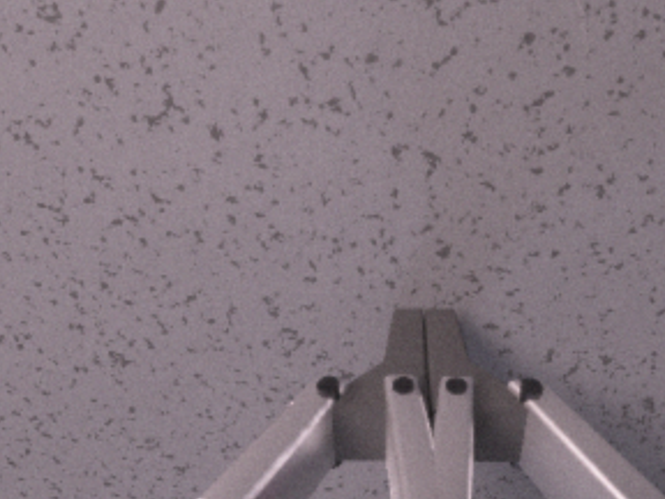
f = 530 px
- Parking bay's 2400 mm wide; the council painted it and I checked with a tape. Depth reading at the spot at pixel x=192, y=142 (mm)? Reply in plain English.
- Its depth is about 120 mm.
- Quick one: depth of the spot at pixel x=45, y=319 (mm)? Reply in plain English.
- About 148 mm.
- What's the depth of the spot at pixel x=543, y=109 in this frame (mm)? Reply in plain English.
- Roughly 107 mm.
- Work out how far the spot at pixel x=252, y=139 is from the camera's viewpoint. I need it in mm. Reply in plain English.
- I'd say 118 mm.
